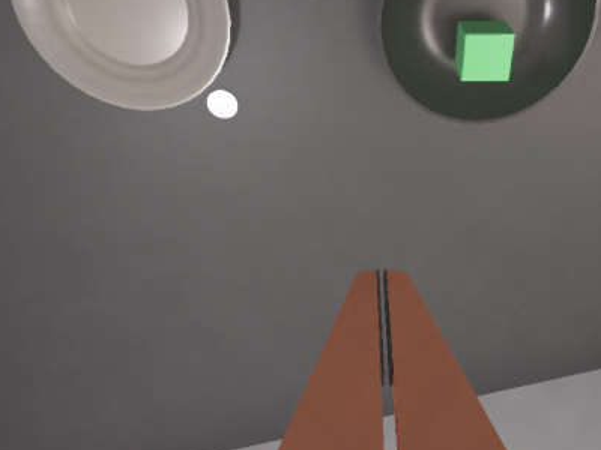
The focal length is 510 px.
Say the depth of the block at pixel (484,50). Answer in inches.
13.2
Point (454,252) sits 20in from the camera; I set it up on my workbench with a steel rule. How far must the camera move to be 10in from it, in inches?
10
